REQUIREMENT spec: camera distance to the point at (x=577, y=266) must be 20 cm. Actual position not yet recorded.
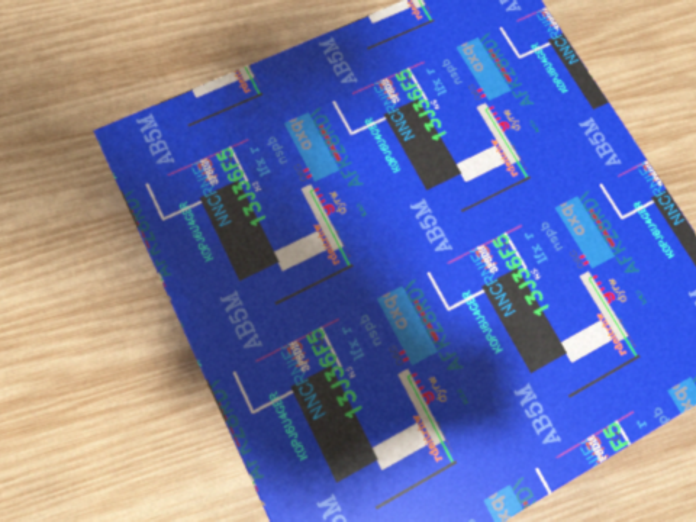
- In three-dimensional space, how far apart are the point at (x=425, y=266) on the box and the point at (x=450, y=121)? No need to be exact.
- 5 cm
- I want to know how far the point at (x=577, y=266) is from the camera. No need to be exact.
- 18 cm
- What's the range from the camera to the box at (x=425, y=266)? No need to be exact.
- 18 cm
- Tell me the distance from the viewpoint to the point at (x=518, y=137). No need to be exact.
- 19 cm
